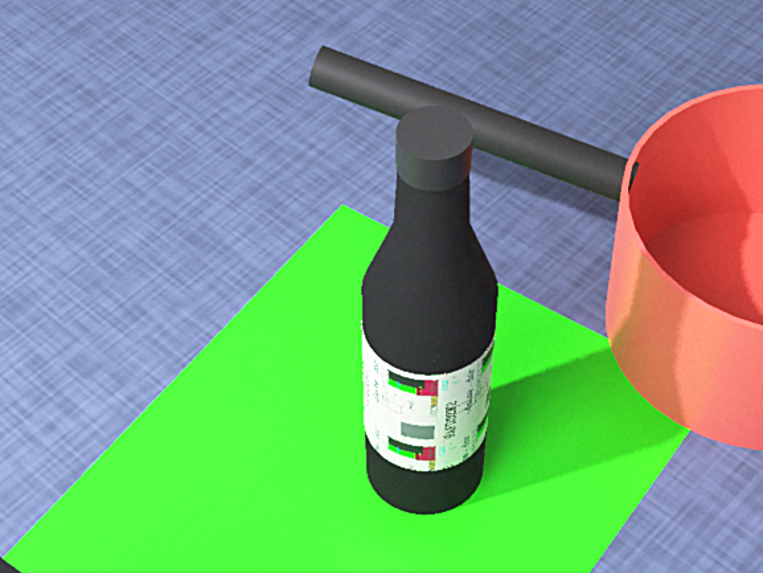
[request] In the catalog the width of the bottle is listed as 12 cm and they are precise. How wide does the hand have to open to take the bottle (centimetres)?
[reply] 12 cm
